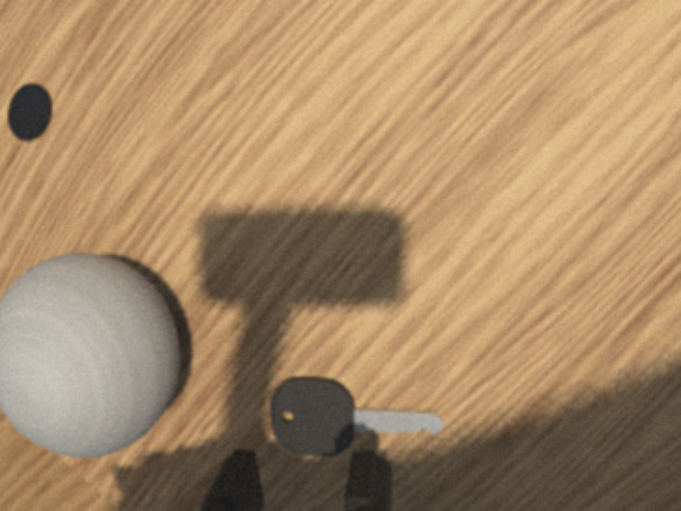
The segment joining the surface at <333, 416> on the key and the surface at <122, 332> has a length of 7.1 cm.
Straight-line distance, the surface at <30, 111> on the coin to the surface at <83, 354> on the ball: 9.3 cm.
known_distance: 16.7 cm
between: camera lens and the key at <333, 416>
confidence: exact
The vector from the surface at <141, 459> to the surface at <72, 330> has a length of 8.3 cm.
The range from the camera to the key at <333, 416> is 16.7 cm.
